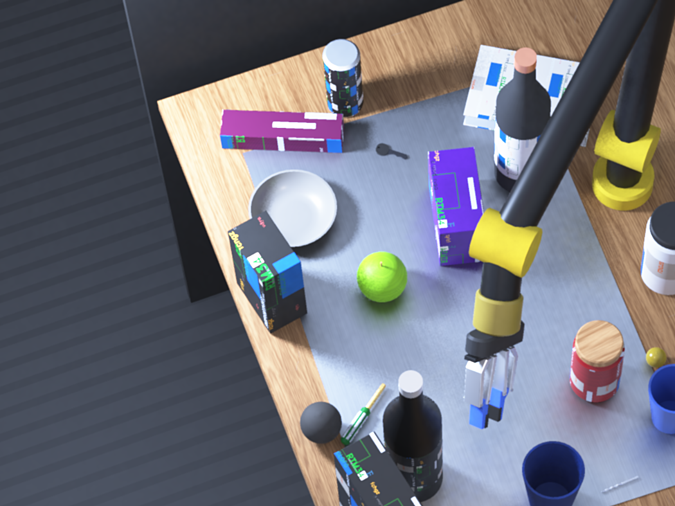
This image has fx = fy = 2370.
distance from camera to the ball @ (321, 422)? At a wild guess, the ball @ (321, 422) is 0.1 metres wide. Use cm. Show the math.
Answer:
Actual span ≈ 5.5 cm
Edges: (306, 407), (335, 437)
Apparent span = sqrt((335 - 306)^2 + (437 - 407)^2) = 42 px
Depth = focal length * actual span / apparent span = 2370 * 5.5 / 42 = 310.4 cm
